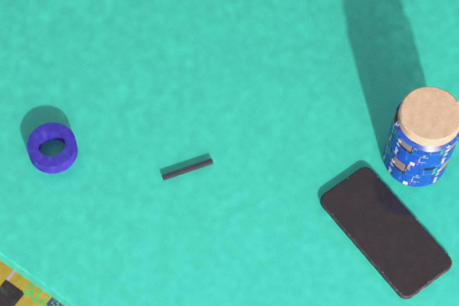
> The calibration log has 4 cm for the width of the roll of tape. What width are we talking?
I'll go with the given 4 cm.
